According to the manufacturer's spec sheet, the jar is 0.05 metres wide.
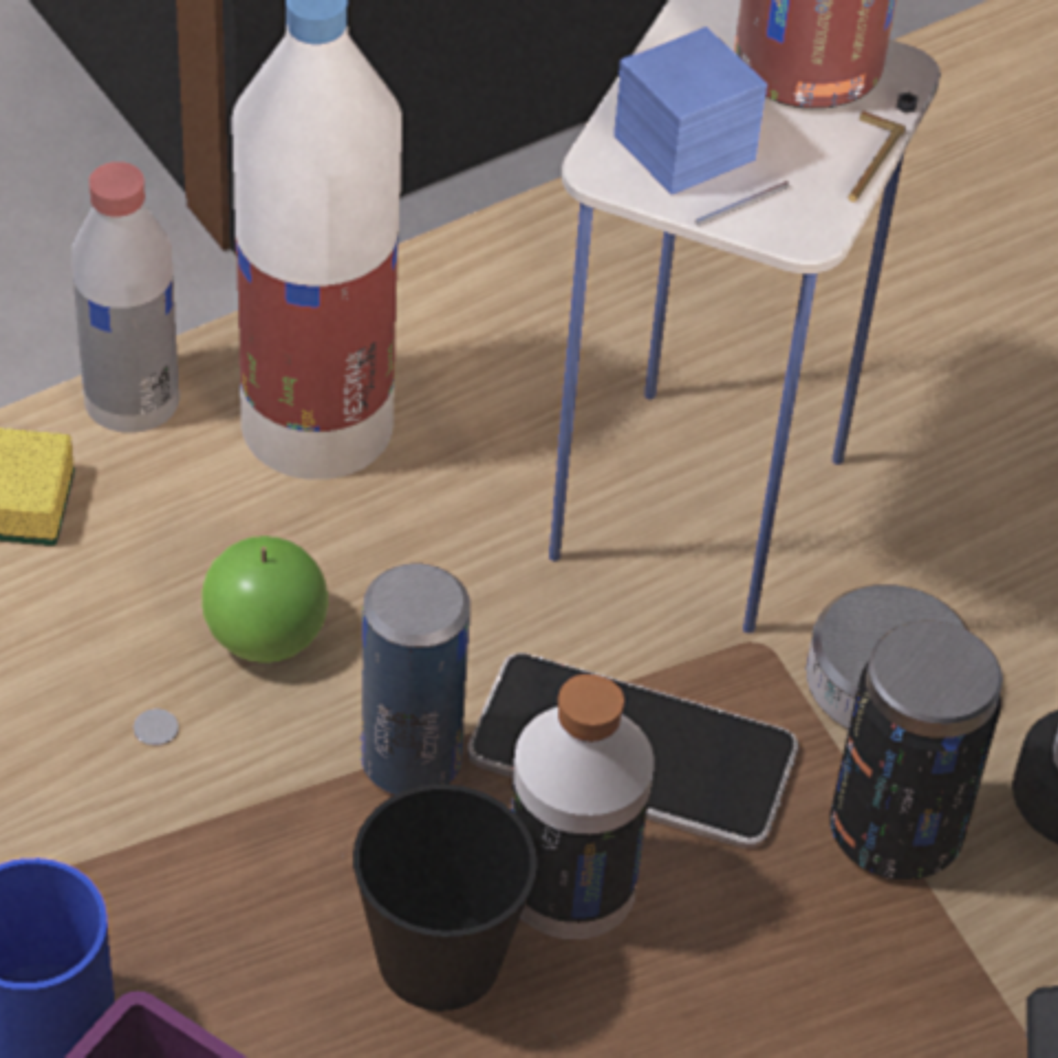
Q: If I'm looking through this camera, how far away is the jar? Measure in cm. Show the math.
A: Real span = 5.0 cm (your figure)
Endpoints: (846, 732), (983, 766)
Apparent span = sqrt((983 - 846)**2 + (766 - 732)**2) = 141 px
Focal length ~ 2990 px
Depth = focal length * real span / apparent span = 2990 * 5.0 / 141 = 106.0 cm
